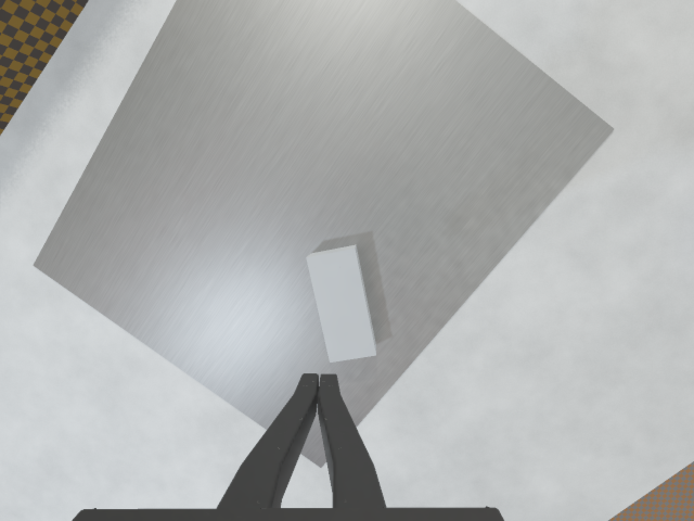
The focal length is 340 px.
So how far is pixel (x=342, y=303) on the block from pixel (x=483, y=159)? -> approx. 16.3 centimetres
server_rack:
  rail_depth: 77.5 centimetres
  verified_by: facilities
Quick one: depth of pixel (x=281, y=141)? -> approx. 28 centimetres
